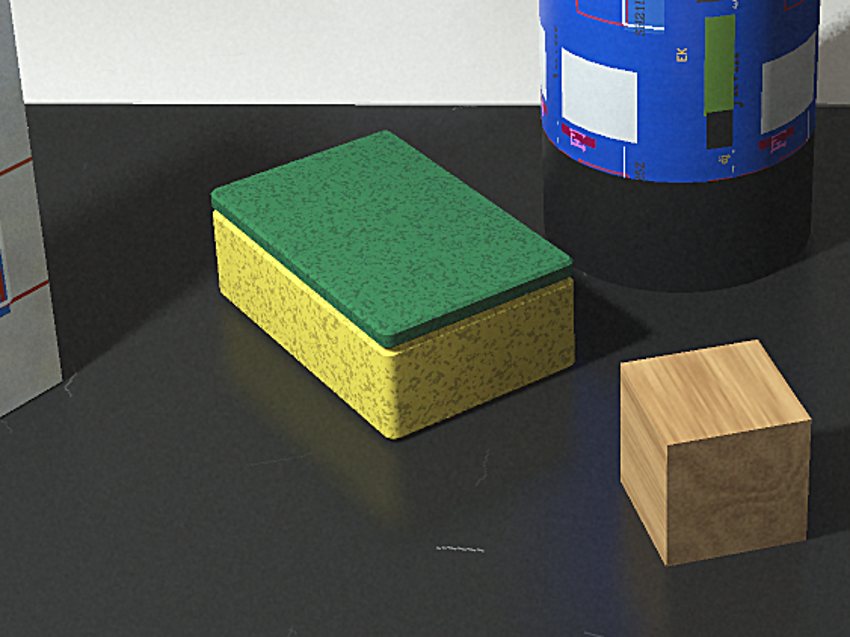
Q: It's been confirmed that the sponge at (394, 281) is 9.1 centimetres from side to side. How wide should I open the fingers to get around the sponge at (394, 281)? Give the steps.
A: Physical size = 9.1 cm (as stated)
Answer: 9.1 cm
